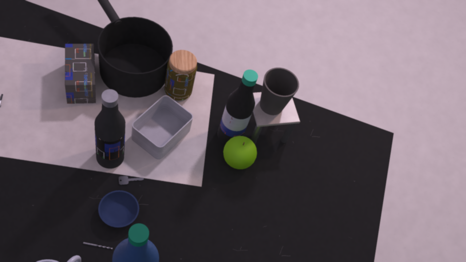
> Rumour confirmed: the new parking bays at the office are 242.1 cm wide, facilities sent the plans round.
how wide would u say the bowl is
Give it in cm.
About 8.1 cm
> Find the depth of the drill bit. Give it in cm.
About 108 cm
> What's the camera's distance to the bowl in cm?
About 112.7 cm
